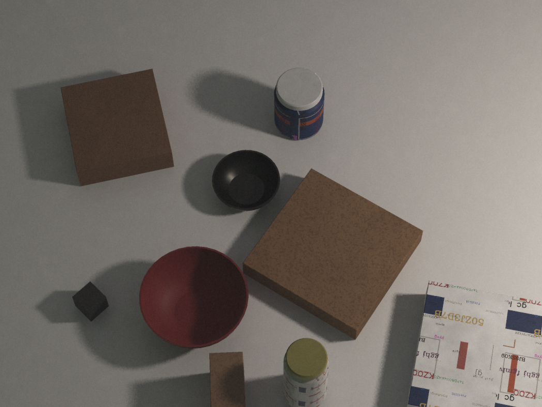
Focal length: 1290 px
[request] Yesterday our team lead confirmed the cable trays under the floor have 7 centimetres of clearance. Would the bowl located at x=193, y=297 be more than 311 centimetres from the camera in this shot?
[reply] No
